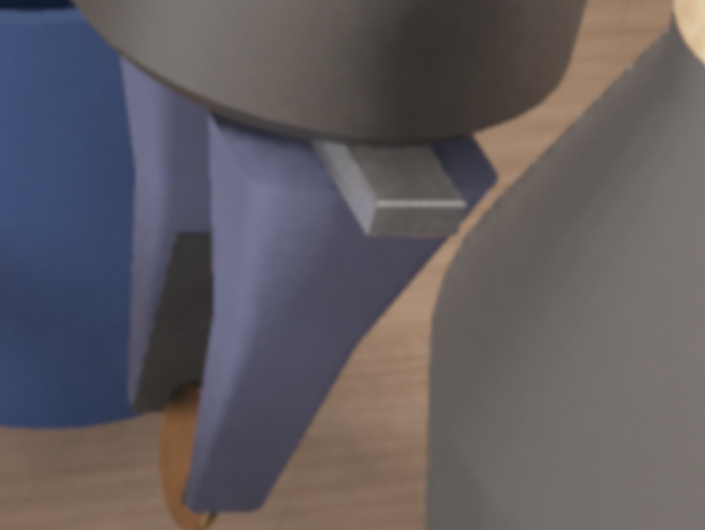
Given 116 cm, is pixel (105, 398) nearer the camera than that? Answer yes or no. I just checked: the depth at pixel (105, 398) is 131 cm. No
